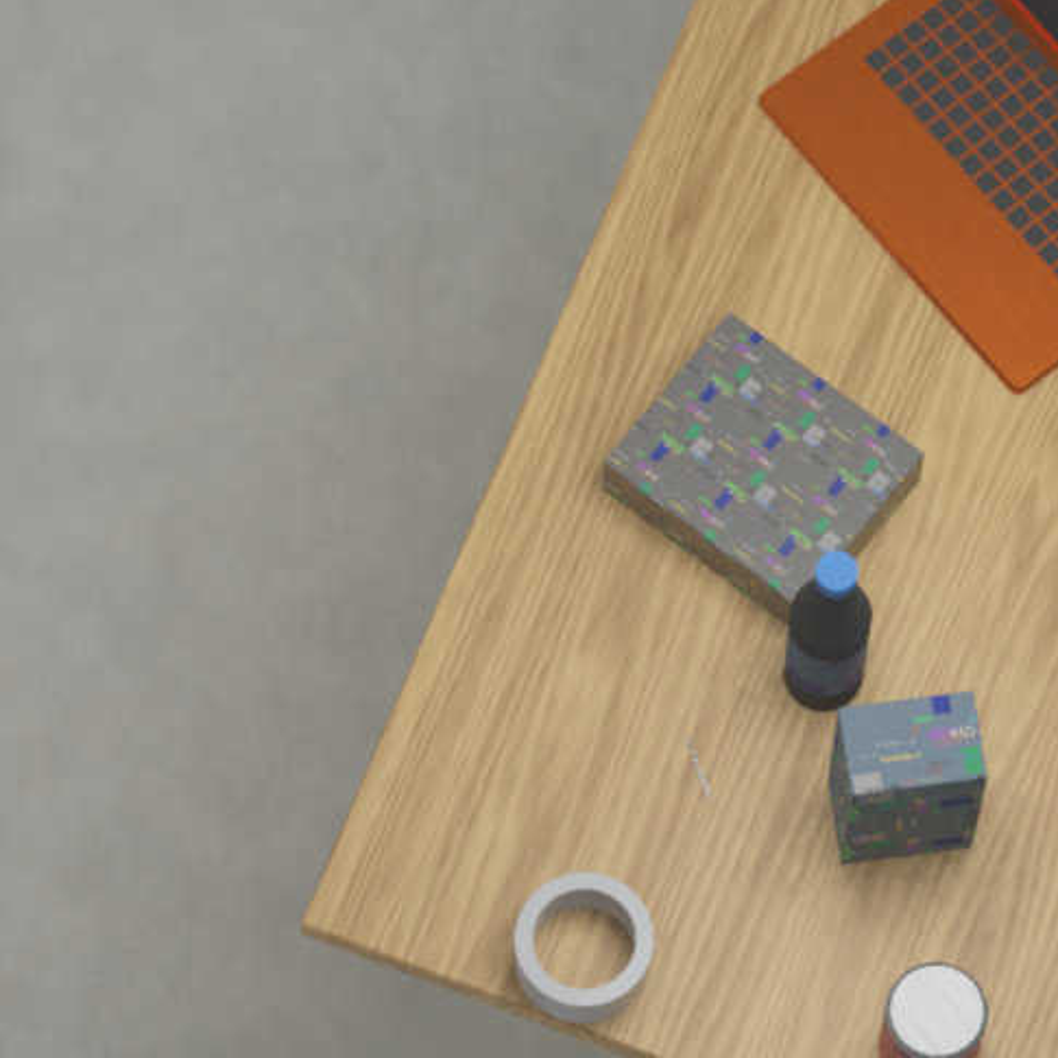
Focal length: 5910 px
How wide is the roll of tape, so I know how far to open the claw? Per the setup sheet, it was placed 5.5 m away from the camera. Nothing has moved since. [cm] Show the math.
Depth = 550.0 cm (given)
Edges: (515, 947), (651, 947)
Span in pixels = 651 - 515 = 136 px
Actual span = depth * span in pixels / focal length = 550.0 * 136 / 5910 = 12.7 cm
